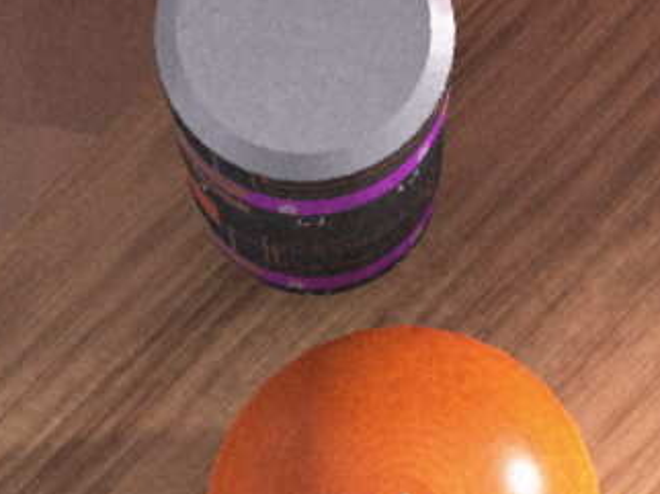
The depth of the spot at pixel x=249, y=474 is 66.1 centimetres.
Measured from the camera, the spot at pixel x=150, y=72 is 109.1 centimetres away.
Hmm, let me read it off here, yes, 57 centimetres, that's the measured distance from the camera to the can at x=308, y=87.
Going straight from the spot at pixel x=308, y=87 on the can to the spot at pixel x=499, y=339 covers 13.5 centimetres.
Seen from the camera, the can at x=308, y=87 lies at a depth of 57 centimetres.
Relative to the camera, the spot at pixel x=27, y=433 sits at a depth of 68.9 centimetres.
